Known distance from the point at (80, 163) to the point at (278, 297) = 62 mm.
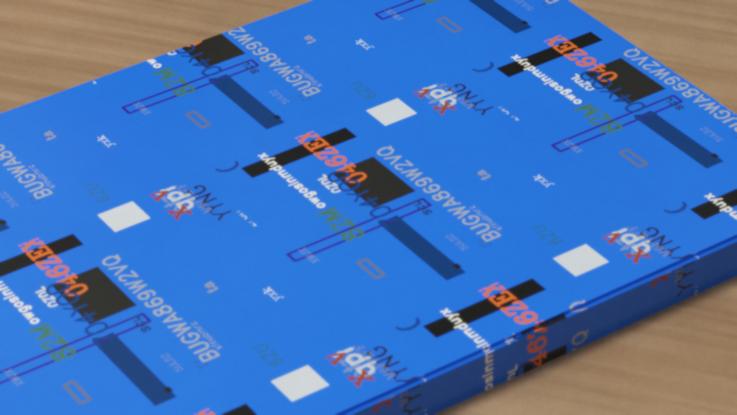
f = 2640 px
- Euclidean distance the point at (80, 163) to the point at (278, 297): 62 mm
